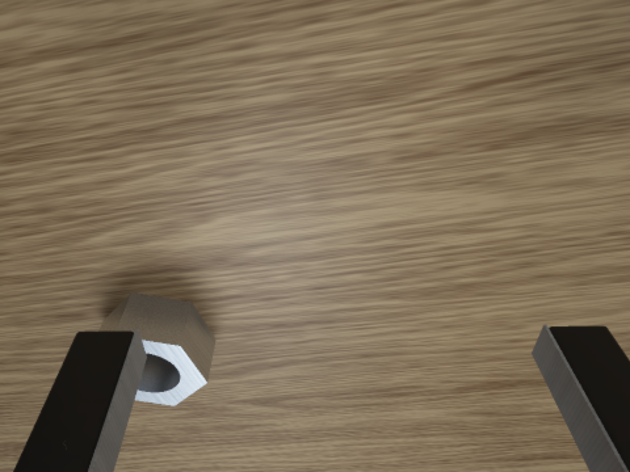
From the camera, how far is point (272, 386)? 8 in
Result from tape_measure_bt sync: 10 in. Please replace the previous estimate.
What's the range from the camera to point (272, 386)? 10 in
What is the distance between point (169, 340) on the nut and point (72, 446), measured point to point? 4 in
